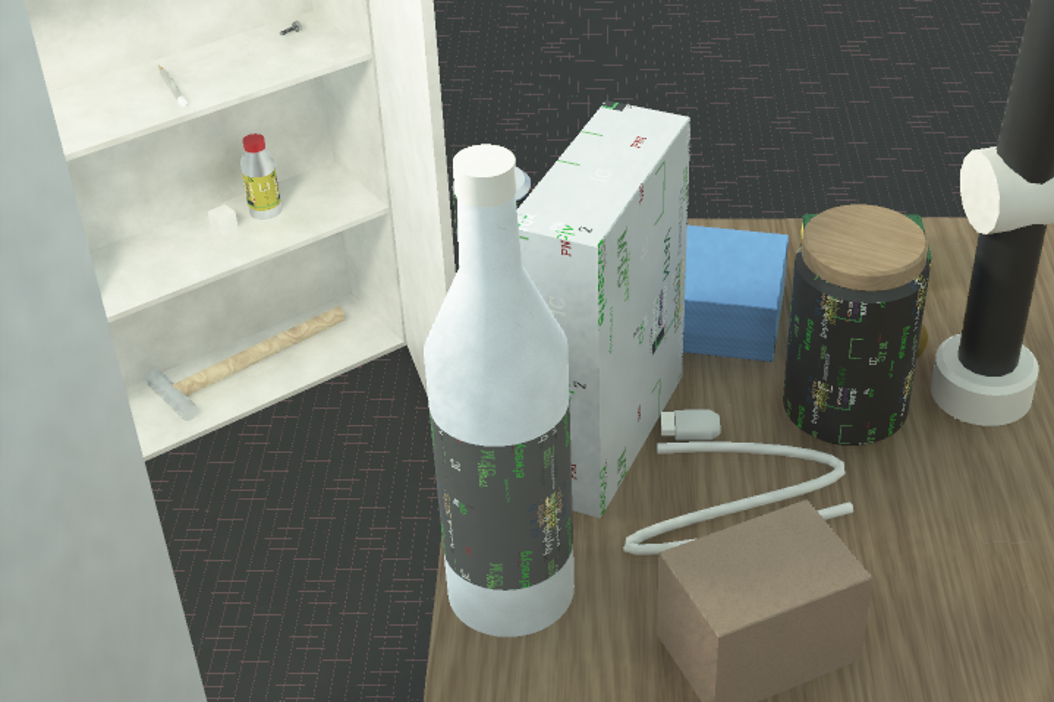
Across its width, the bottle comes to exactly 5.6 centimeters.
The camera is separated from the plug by 79.2 centimeters.
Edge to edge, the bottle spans 5.6 centimeters.
